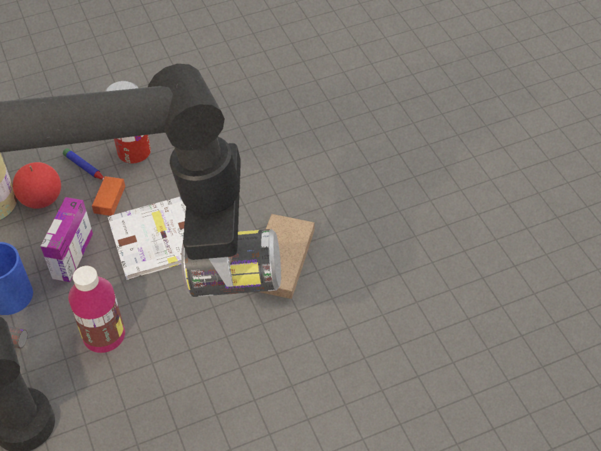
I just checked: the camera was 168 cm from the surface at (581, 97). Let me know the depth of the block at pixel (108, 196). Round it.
about 152 cm
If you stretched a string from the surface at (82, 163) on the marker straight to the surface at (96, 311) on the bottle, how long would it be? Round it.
about 38 cm
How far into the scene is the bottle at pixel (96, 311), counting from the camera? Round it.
about 128 cm
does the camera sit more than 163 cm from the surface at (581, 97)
yes
